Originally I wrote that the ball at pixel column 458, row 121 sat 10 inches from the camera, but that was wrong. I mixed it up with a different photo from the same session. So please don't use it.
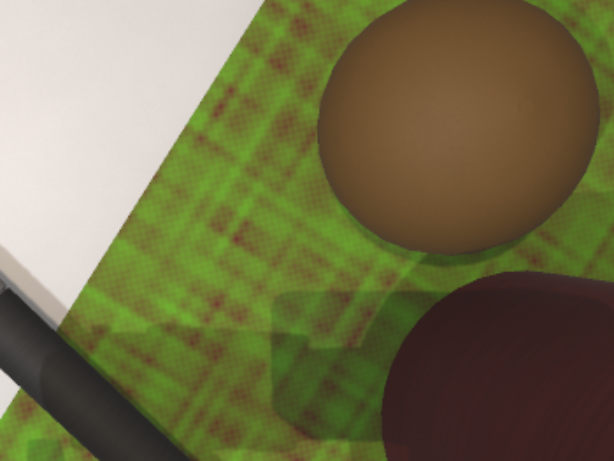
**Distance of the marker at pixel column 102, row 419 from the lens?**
That's 7.1 inches.

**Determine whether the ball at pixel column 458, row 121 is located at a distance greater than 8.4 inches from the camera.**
No.

